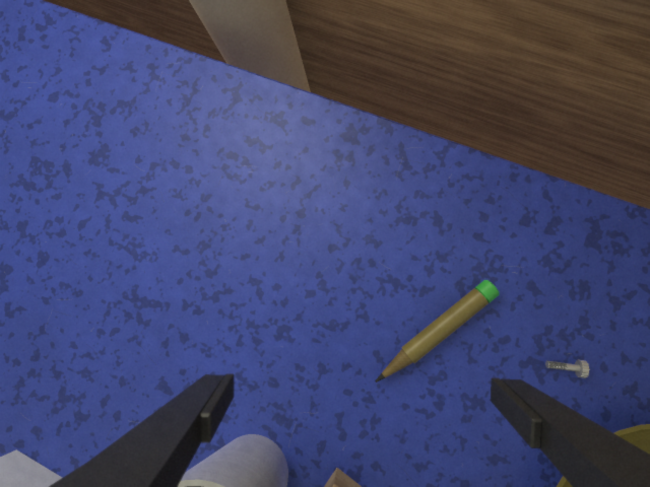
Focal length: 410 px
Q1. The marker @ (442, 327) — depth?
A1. 29 cm

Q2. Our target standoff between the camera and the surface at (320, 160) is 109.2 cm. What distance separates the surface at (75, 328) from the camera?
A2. 33.2 cm

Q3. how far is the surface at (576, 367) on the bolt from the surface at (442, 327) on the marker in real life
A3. 9.5 cm

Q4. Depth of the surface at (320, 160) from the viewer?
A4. 32.9 cm

